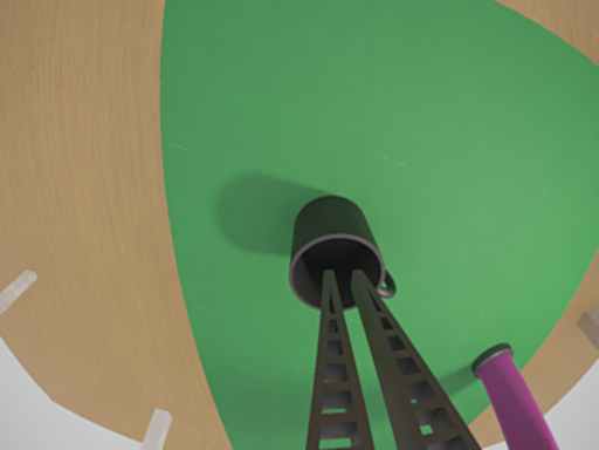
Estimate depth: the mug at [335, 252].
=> 29.4 centimeters
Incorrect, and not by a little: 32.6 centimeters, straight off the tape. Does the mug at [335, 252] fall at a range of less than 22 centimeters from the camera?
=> No
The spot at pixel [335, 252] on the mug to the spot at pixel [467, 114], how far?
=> 22.4 centimeters
